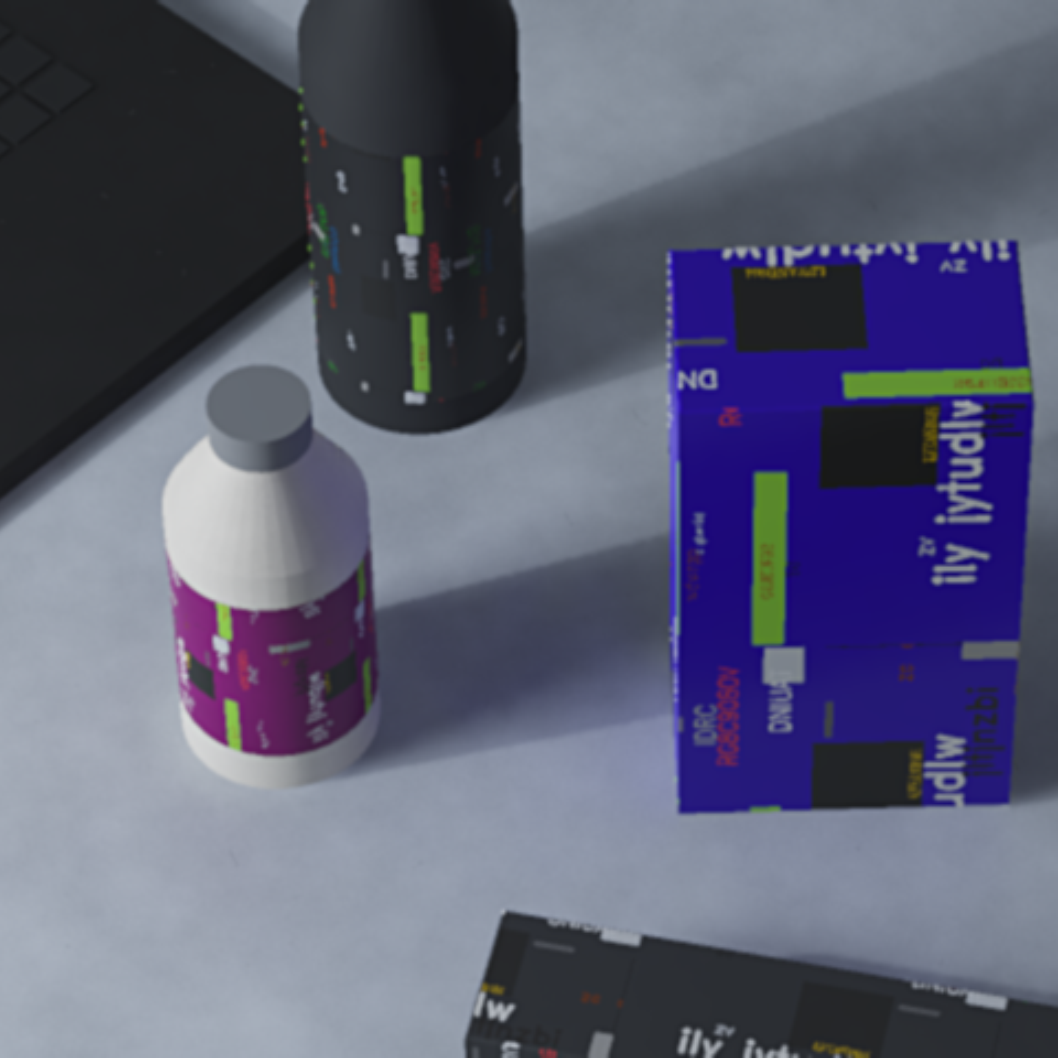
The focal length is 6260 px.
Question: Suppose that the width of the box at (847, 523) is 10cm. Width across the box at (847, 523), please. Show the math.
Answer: Physical span ≈ 10.0 cm (given)
No estimate is needed, so the answer is 10.0 cm.
